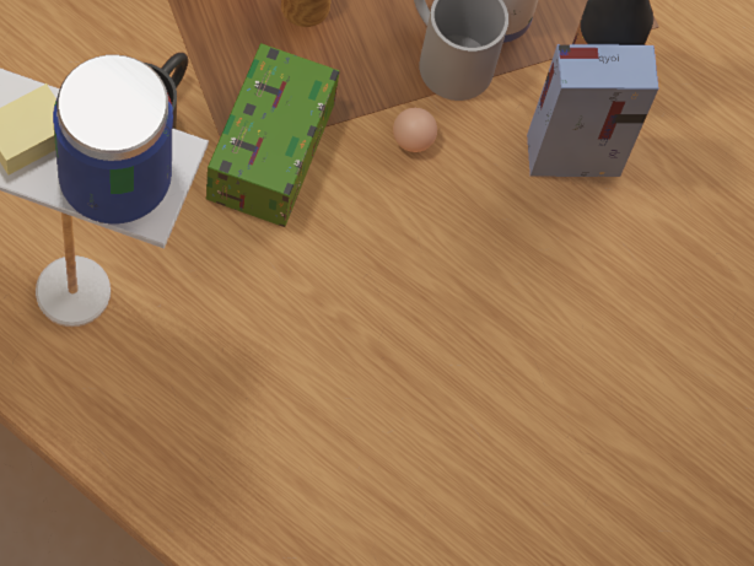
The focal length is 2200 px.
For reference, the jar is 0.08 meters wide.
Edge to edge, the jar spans 0.08 meters.
